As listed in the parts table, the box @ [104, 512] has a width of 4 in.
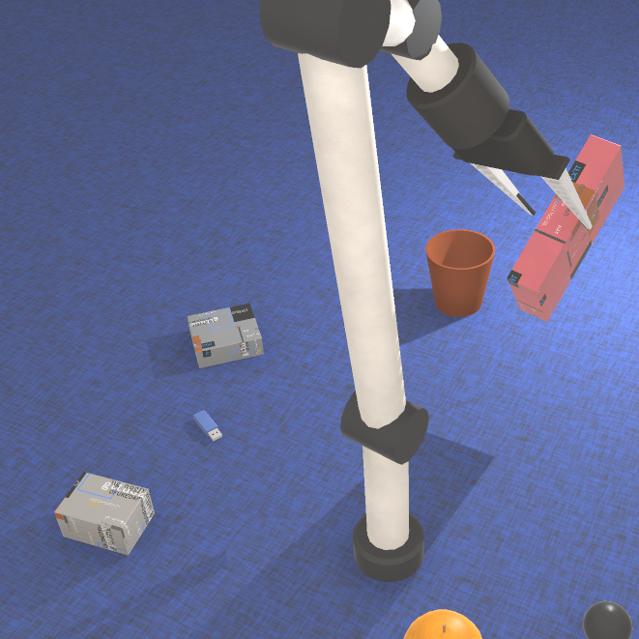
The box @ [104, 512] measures 4 in across.
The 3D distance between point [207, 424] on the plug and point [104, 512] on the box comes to 8 in.
